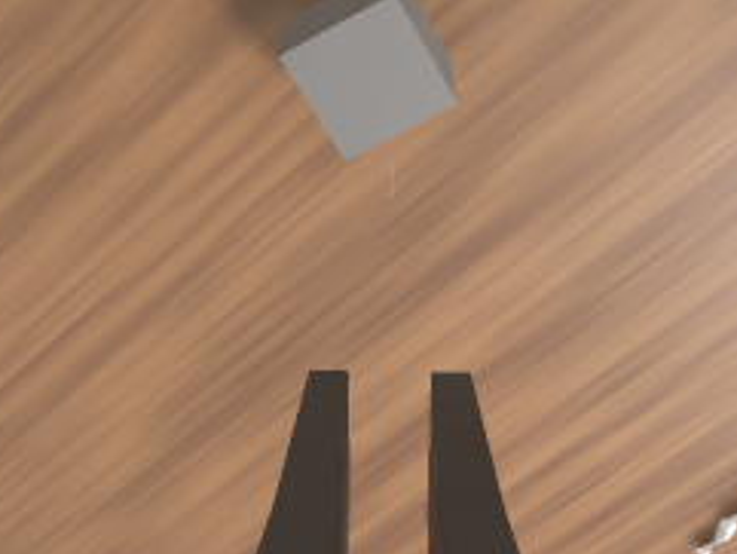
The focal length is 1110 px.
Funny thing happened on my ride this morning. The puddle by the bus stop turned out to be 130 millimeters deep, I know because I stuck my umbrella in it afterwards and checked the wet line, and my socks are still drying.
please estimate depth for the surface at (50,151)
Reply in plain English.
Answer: Looks like 231 millimeters.
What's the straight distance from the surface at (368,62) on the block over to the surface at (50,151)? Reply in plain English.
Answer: About 76 millimeters apart.
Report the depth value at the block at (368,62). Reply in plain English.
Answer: It's about 195 millimeters away.
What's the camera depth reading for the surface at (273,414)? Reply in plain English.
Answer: Somewhere near 264 millimeters.
